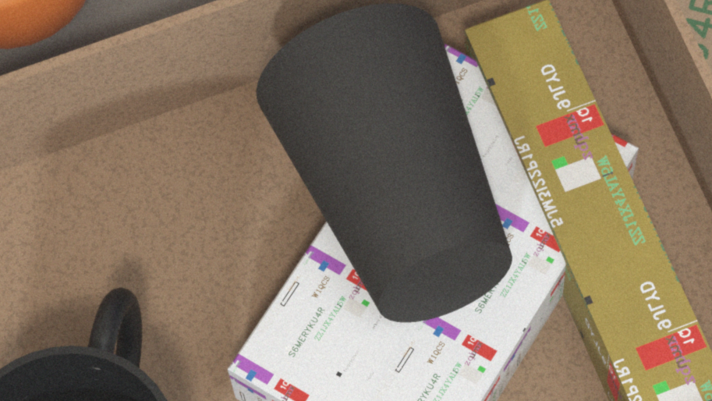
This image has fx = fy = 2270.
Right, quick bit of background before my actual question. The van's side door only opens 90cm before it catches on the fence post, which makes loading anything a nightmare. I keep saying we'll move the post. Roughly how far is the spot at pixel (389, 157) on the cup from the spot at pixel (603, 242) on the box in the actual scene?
9.7cm
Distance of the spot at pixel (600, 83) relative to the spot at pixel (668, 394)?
16cm
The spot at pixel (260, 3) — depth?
90.9cm
